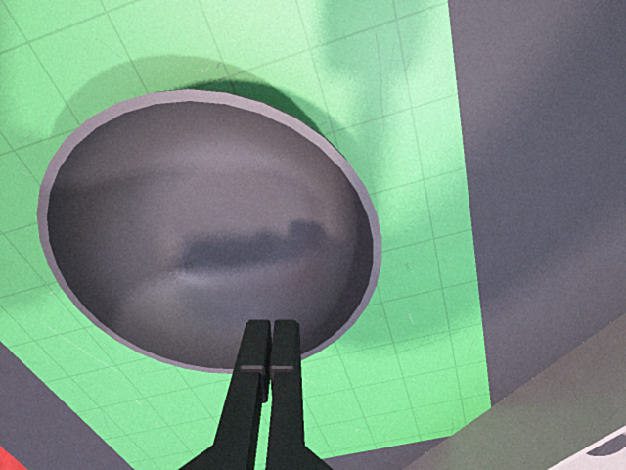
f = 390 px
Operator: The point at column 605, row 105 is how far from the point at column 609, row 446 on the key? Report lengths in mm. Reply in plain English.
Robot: Straight-line distance, the point at column 609, row 446 on the key to the point at column 605, row 105: 231 mm.
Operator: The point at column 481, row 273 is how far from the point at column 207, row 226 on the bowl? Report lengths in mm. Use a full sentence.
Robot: From the point at column 207, row 226 on the bowl to the point at column 481, row 273 it is 128 mm.
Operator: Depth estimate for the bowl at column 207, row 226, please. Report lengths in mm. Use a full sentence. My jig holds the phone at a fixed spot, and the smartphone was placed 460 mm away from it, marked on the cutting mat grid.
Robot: The bowl at column 207, row 226 is at a depth of 164 mm.
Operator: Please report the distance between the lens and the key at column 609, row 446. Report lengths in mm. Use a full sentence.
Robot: The distance between the lens and the key at column 609, row 446 is 253 mm.
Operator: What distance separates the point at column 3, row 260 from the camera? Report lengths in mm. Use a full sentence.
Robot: Relative to the camera, the point at column 3, row 260 sits at a depth of 177 mm.
